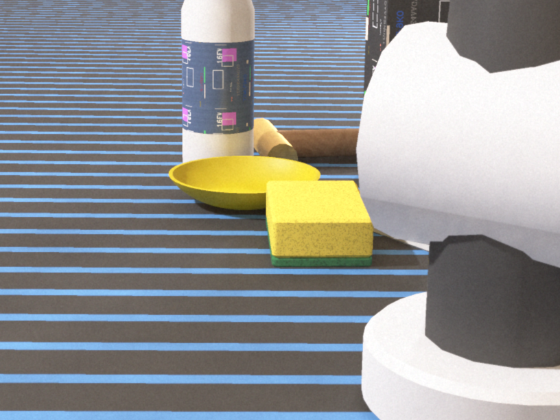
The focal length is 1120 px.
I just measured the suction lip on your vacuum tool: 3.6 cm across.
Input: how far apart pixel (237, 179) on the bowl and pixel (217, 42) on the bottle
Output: Around 11.1 cm.
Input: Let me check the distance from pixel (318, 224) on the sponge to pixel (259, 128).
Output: Around 31.6 cm.
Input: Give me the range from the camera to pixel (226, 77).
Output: Around 90.7 cm.
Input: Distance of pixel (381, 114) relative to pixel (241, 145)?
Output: Around 45.1 cm.
